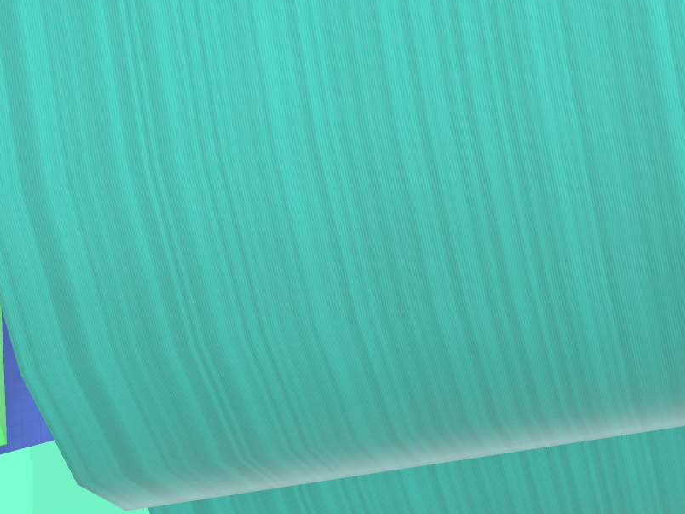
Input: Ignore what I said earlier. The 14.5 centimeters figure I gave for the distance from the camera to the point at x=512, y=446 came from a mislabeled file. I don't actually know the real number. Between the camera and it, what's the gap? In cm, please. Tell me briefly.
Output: Estimated at 31 centimeters.
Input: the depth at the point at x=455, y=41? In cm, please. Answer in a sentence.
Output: I'd say 26.6 centimeters.
